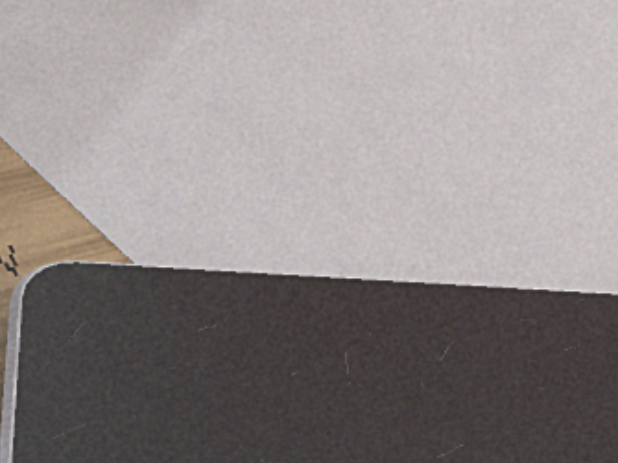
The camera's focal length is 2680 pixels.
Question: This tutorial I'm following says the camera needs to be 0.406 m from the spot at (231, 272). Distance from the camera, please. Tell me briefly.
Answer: The camera is 0.445 m from the spot at (231, 272).

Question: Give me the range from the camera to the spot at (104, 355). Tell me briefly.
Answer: 0.429 m or so.

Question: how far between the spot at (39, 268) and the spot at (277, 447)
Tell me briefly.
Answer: About 0.053 m.

